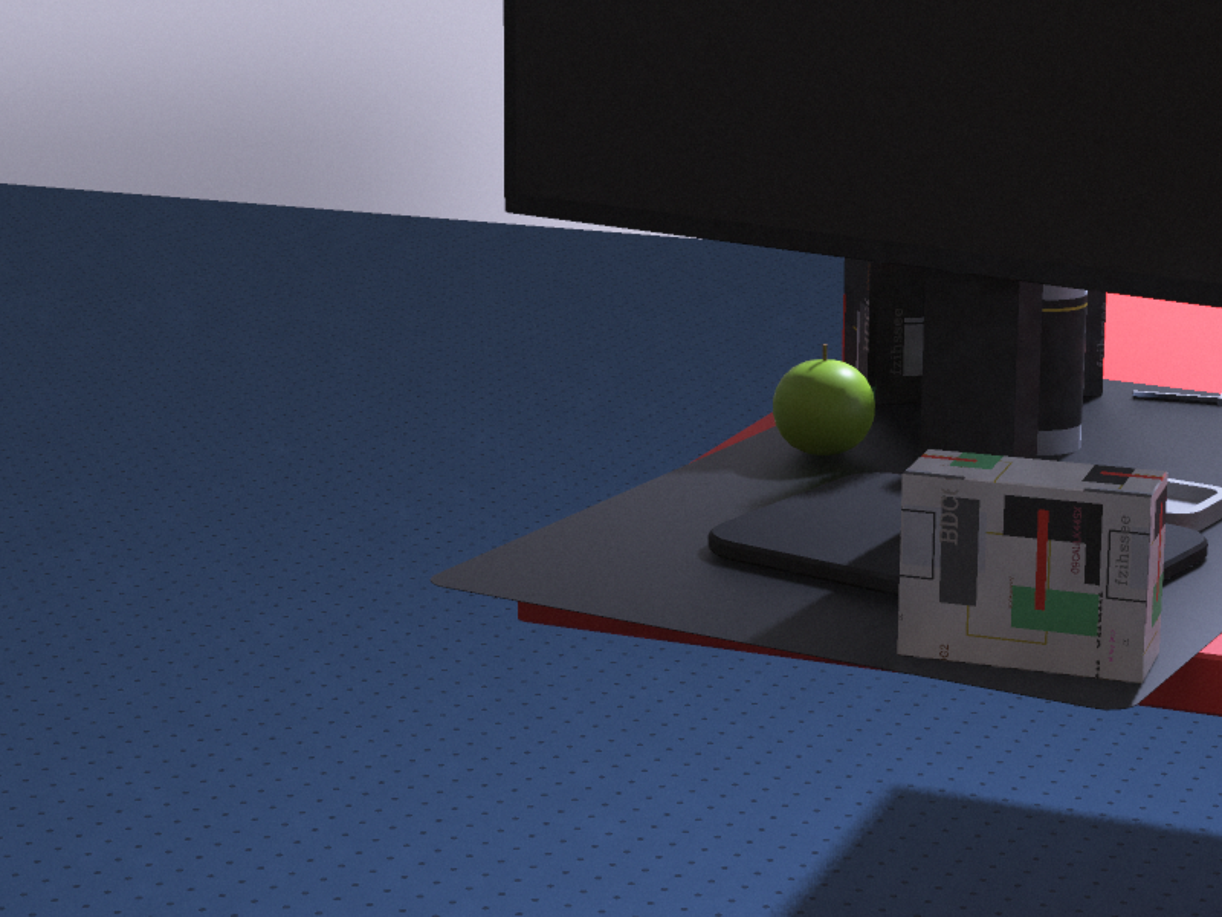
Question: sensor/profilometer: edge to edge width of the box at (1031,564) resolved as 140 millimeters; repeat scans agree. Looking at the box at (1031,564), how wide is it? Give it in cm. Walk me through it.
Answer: True size = 14.0 cm (from the question)
No estimate is needed, so the answer is 14.0 cm.
